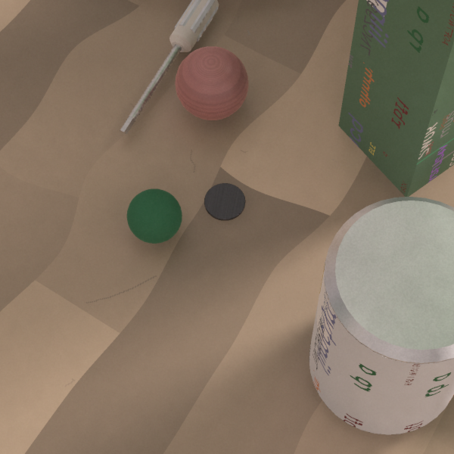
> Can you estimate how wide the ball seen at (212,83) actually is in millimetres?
~38 millimetres.
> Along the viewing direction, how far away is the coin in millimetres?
~554 millimetres.
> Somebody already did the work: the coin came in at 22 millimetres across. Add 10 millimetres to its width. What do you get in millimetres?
32 millimetres.
